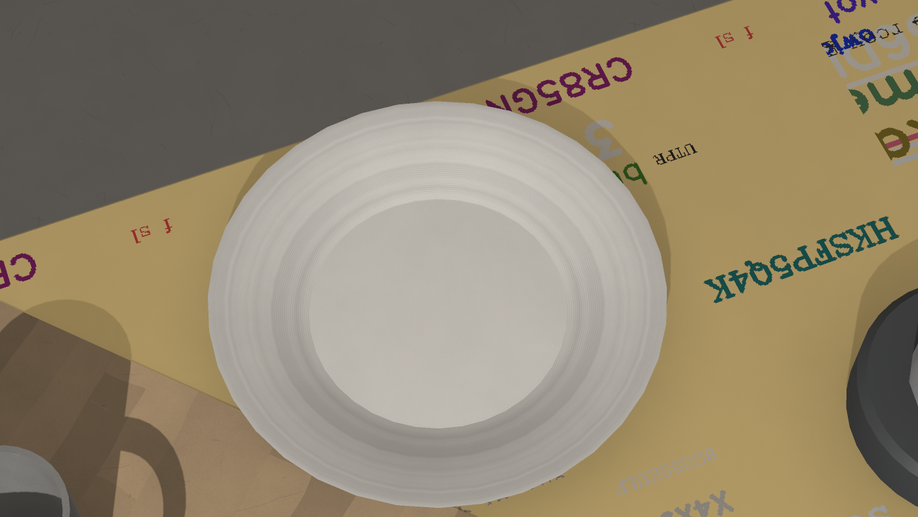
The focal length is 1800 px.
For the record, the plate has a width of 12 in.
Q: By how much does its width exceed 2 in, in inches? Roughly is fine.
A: 10 in
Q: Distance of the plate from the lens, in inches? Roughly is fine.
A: 48 in
